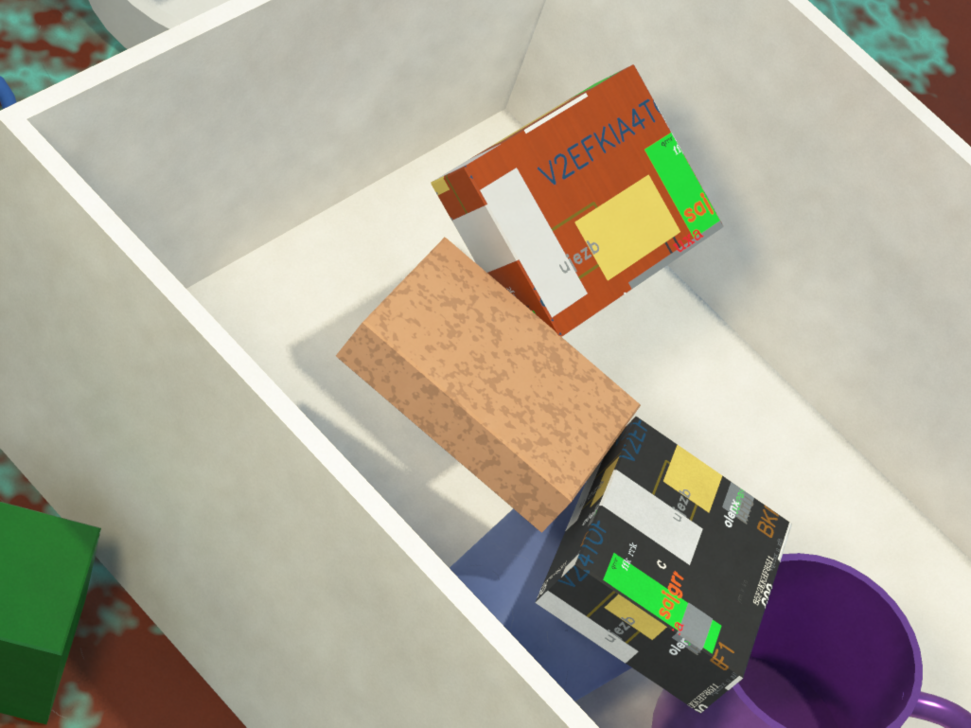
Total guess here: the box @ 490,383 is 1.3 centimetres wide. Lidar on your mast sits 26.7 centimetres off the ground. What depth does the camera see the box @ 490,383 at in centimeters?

82.9 cm

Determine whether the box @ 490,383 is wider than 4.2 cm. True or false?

true

